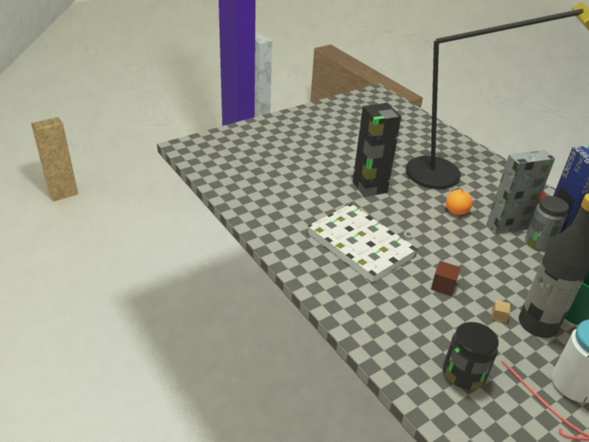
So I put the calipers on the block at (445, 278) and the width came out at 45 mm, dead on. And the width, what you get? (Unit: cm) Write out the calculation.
Real span ~ 4.5 cm (as stated)
So the width is 4.5 cm.
